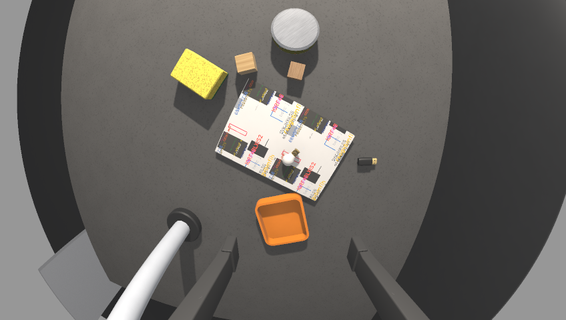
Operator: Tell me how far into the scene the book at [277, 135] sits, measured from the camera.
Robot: Roughly 38.2 centimetres.
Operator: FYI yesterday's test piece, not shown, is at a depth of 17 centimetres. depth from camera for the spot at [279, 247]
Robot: 46.5 centimetres.
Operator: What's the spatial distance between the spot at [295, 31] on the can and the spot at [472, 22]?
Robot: Just about 54.7 centimetres.
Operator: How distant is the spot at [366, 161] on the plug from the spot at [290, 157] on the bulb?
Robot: Somewhere around 15.5 centimetres.
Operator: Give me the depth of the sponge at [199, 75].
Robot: Close to 32.5 centimetres.
